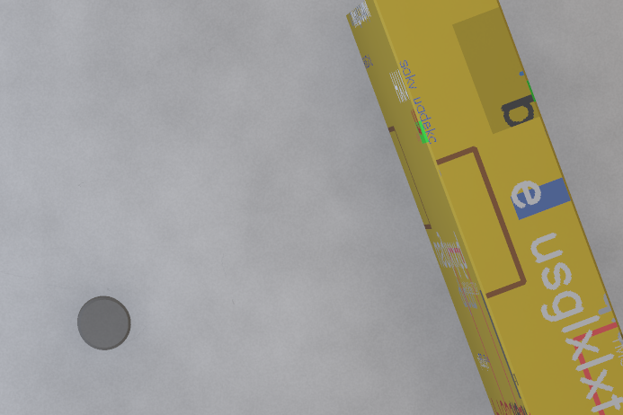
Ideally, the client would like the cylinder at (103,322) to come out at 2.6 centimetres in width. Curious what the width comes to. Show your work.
Distance from the camera: about 117.7 cm
Opposite edges: (84, 304), (122, 342)
Size in pixels = sqrt((122 - 84)^2 + (342 - 304)^2) = 54 px
Focal length: about 3280 px
Physical size = distance from the camera * size in pixels / focal length = 117.7 * 54 / 3280 = 1.9 cm
